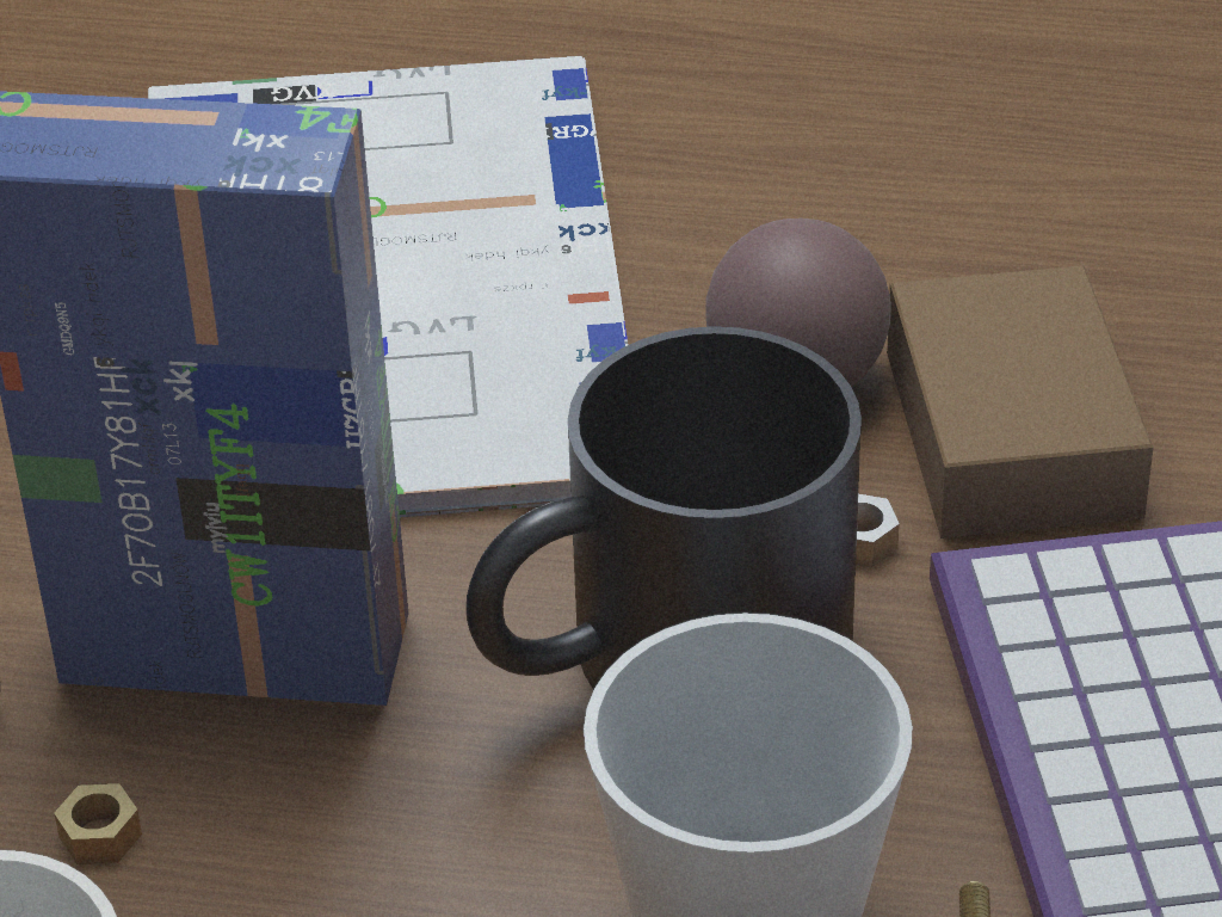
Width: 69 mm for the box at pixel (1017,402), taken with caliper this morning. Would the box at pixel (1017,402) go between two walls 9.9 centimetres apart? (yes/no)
Yes
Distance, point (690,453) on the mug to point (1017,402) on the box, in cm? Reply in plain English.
Straight line: 10.3 centimetres.
